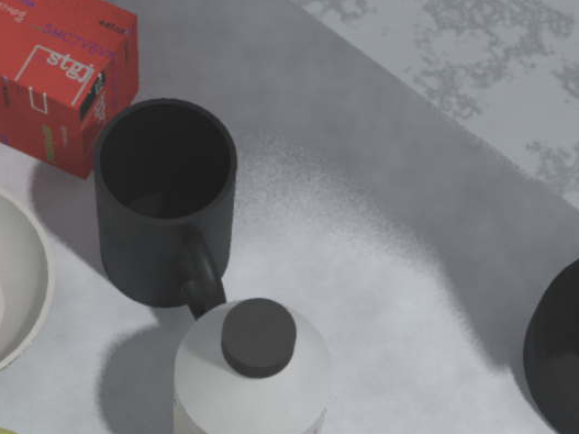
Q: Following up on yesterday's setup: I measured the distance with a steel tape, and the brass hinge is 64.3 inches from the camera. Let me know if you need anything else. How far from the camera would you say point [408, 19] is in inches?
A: 72.4
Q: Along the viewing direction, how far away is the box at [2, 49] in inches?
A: 31.5
